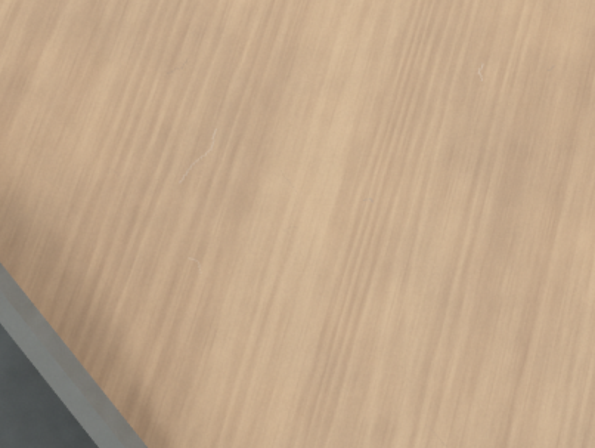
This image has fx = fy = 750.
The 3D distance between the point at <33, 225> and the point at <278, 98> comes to 98 mm.
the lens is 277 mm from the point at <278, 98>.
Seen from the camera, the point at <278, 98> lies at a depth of 277 mm.
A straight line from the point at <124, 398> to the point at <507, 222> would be 151 mm long.
